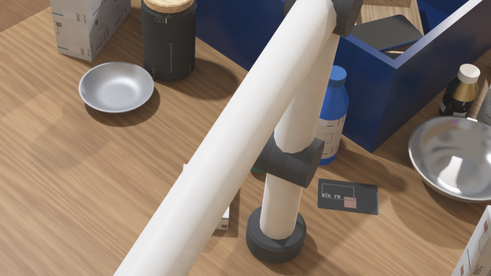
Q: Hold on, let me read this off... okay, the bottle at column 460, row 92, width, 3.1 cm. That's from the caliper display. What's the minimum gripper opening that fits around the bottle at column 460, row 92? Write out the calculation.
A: Real size ≈ 3.1 cm (given)
There's nothing to calculate: the width is 3.1 cm.
